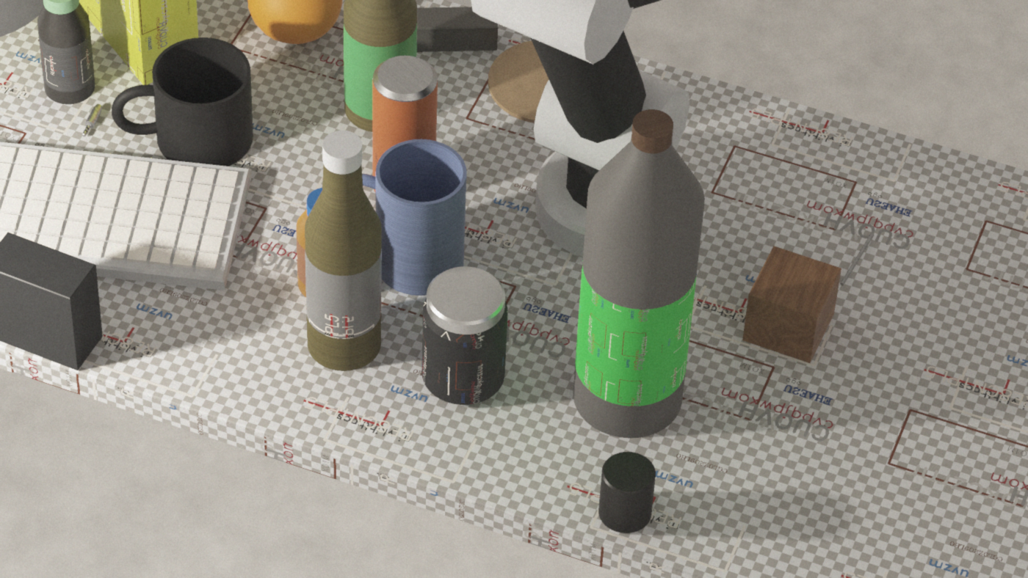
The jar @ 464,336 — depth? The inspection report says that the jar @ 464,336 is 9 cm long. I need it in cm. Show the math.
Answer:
True size ≈ 9.0 cm (your figure)
Endpoints: (462, 404), (466, 266)
Size in pixels = √((466 − 462)² + (404 − 266)²) = 138 px
Focal length ≈ 3230 px
Distance = focal length × true size ÷ size in pixels = 3230 × 9.0 ÷ 138 = 210.7 cm
